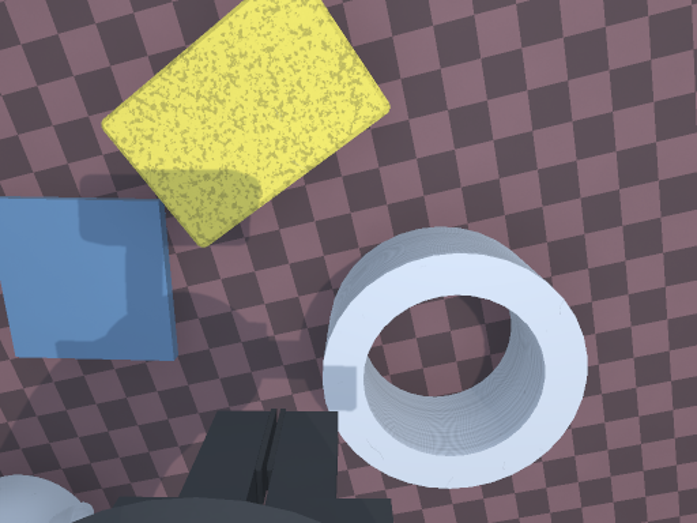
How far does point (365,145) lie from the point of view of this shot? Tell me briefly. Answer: It's roughly 9in from the lens.
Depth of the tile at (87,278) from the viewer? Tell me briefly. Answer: That's 9in.
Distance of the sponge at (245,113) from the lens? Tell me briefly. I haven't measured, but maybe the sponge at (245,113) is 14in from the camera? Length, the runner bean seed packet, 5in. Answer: I'd say 8in.
